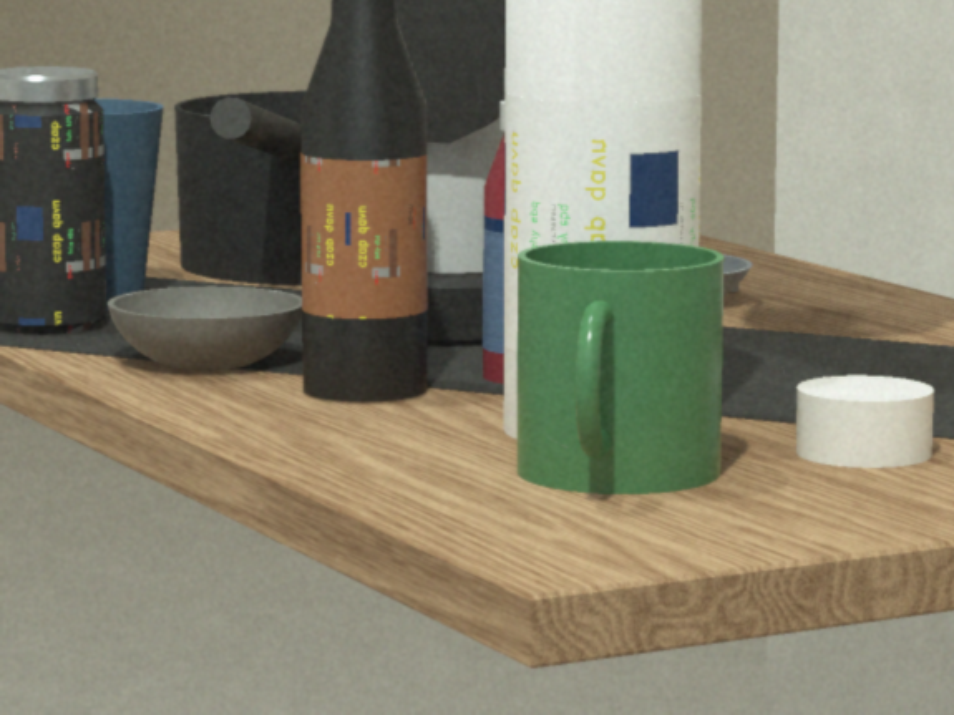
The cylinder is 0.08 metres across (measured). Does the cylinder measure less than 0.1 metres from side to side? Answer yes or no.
Yes.
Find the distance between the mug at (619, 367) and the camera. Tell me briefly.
The camera is 1.99 metres from the mug at (619, 367).
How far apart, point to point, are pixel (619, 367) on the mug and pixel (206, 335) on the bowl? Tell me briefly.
0.43 metres
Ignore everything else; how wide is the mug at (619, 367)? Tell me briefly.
0.12 metres
